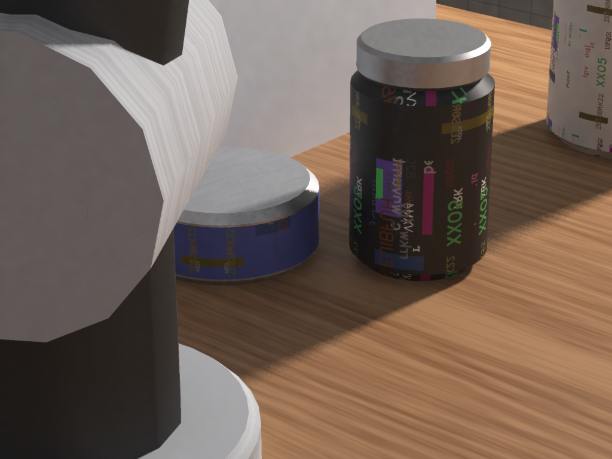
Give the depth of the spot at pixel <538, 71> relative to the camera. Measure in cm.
Roughly 96.8 centimeters.
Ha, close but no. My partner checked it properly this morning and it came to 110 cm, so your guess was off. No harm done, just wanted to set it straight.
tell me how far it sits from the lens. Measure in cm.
110 centimeters.
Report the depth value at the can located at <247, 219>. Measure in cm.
Roughly 78.9 centimeters.
